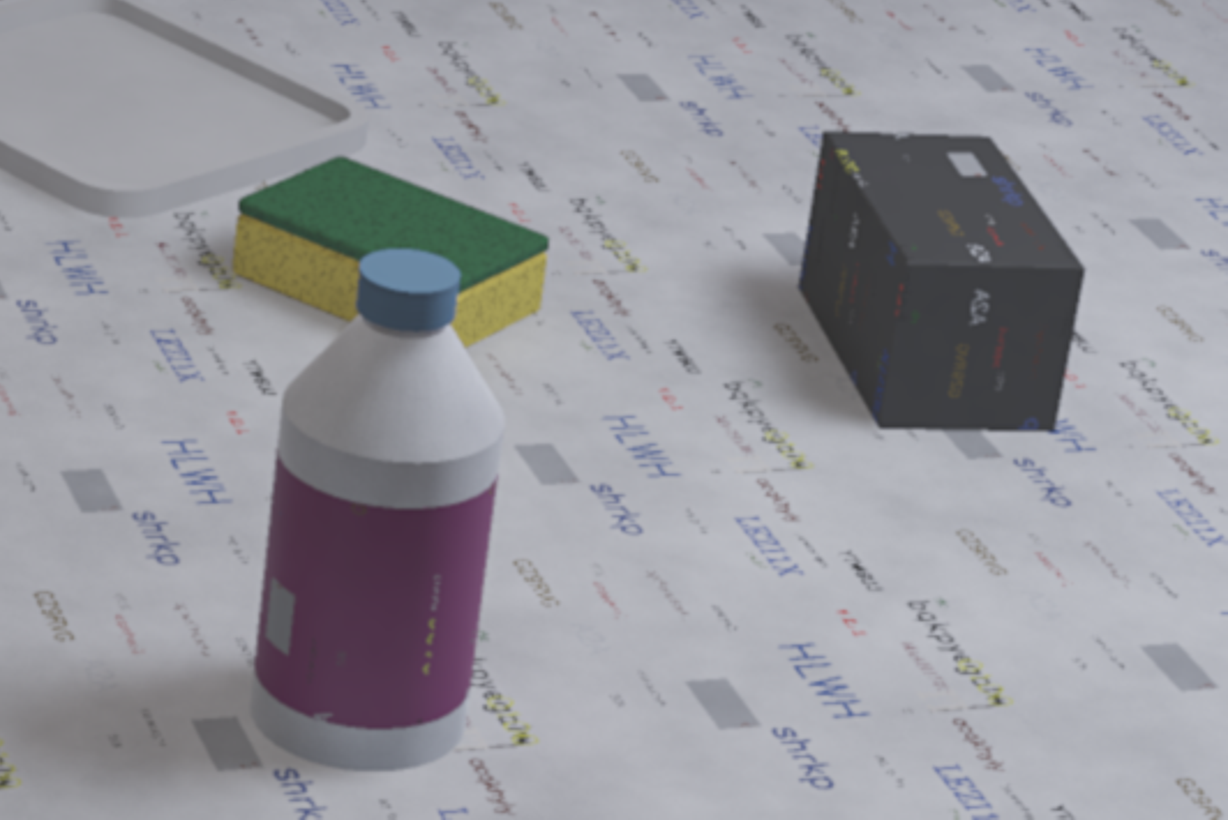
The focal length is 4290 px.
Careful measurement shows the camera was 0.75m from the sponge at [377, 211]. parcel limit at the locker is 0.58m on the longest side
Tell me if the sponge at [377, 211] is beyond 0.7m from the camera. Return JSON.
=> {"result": true}
